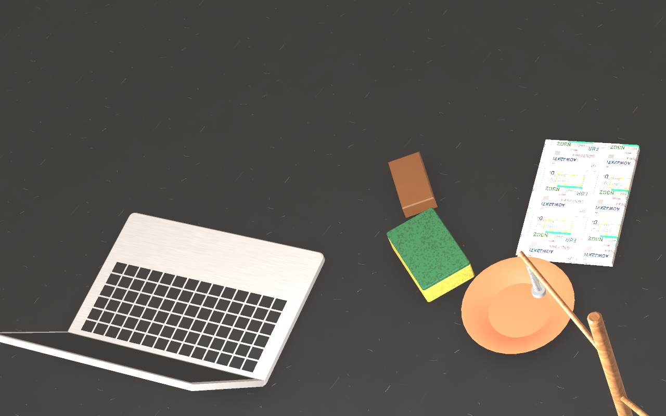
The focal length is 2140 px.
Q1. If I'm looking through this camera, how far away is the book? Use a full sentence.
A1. The range from the camera to the book is 9 feet.

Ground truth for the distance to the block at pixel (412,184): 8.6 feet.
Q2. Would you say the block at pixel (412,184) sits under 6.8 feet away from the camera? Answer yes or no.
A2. no

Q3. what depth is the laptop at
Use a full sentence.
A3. The laptop has a depth from the camera of 8.6 feet.

